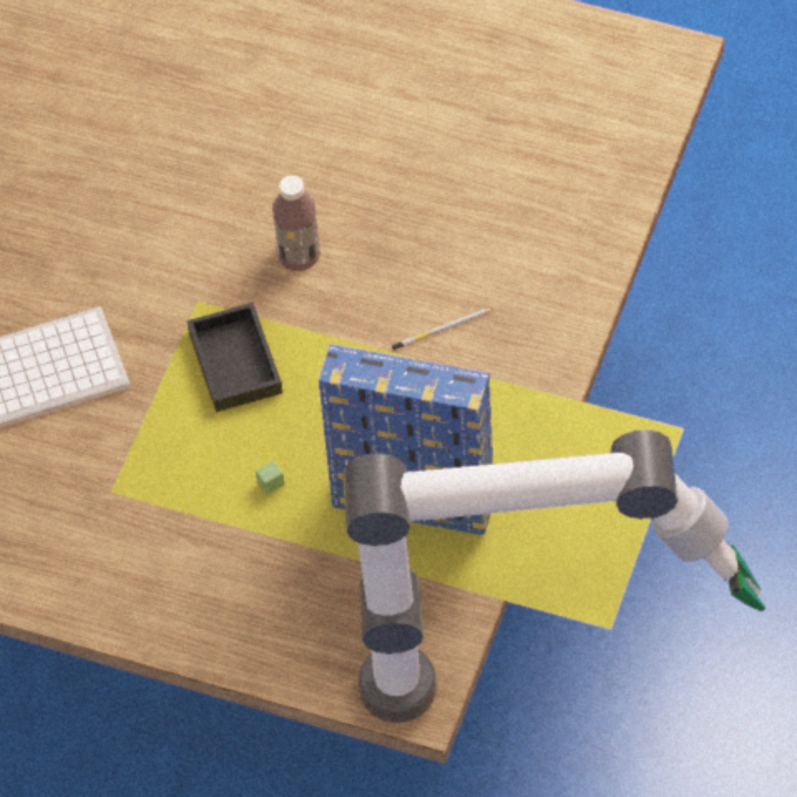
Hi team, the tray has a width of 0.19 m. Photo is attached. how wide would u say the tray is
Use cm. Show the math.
True size ≈ 19.0 cm (from the question)
There's nothing to calculate: the width is 19.0 cm.
